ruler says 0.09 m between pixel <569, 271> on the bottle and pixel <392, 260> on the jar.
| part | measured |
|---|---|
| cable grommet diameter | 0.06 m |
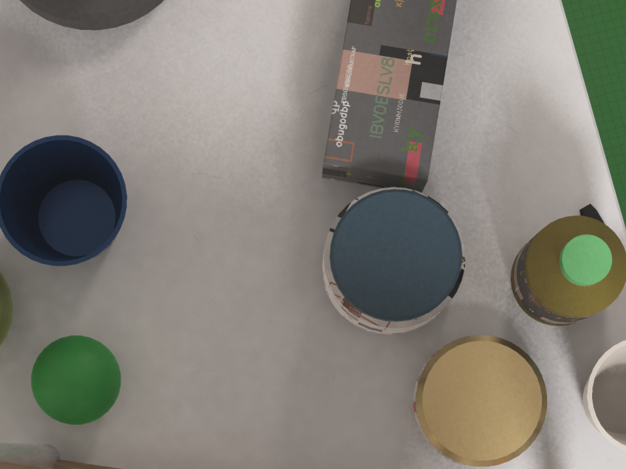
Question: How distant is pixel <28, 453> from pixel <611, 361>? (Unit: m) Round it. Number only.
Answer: 0.31

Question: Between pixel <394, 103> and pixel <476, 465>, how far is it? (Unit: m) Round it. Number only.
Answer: 0.19

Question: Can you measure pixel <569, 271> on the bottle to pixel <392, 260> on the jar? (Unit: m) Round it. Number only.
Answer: 0.09

